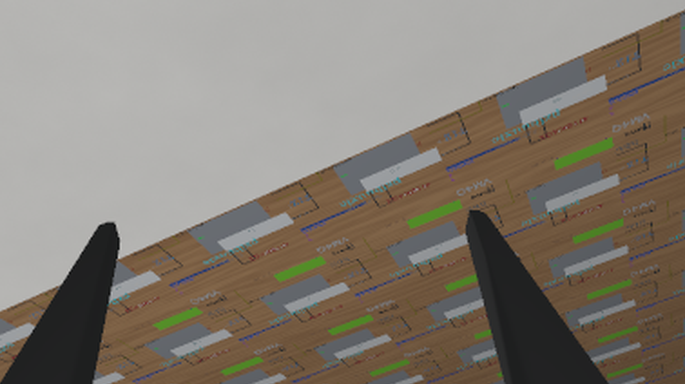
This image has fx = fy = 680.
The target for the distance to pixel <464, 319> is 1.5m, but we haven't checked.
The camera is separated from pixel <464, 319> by 1.9m.
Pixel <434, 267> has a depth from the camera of 1.658m.
